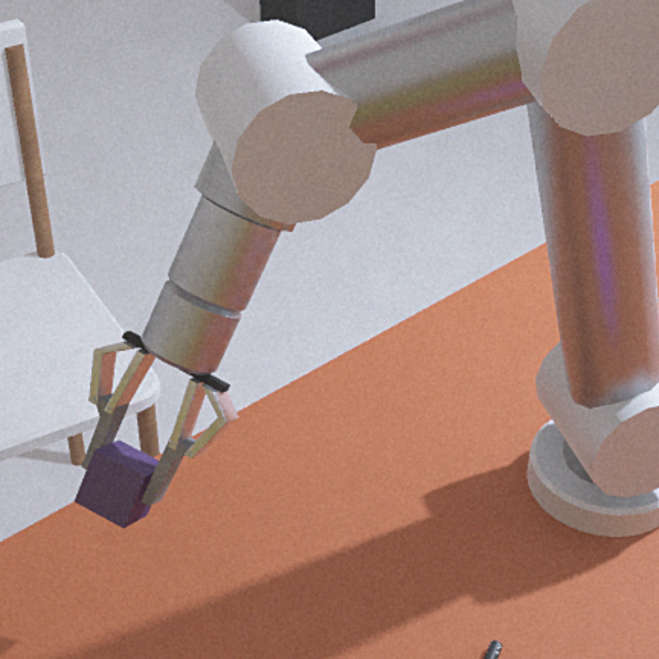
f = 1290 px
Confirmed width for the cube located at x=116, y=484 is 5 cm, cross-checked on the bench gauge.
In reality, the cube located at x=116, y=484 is 5 cm wide.
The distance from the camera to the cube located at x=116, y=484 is 103 cm.
